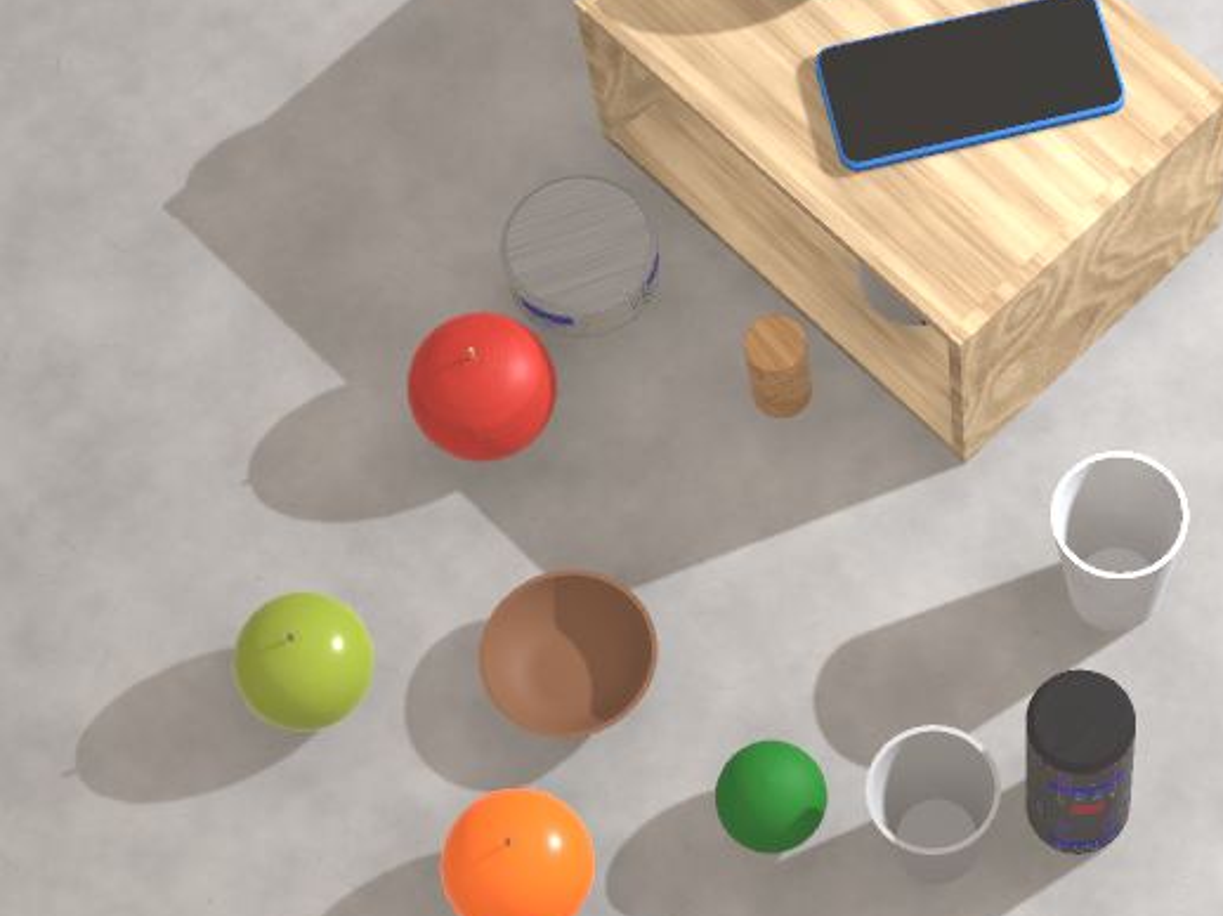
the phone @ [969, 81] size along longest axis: 0.15 metres
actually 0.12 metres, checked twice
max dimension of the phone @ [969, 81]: 0.12 metres
